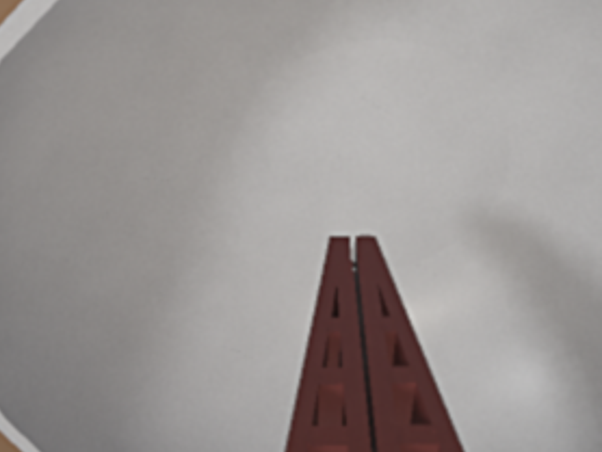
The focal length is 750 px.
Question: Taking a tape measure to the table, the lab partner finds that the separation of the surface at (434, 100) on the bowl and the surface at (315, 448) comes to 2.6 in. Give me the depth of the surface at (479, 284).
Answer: The camera is 5.8 in from the surface at (479, 284).

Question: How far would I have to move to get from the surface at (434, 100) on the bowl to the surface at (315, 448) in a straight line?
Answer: According to the information above, 2.6 in.

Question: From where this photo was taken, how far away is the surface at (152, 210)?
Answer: Depth: 5.1 in.

